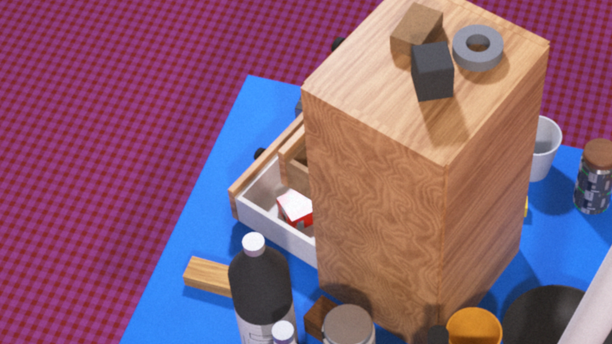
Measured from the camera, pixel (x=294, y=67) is 3.38 m away.
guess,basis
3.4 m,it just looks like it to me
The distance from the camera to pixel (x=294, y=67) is 3.38 m.
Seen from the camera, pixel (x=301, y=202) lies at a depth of 2.02 m.
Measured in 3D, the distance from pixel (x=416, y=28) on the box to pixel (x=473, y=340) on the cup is 0.55 m.
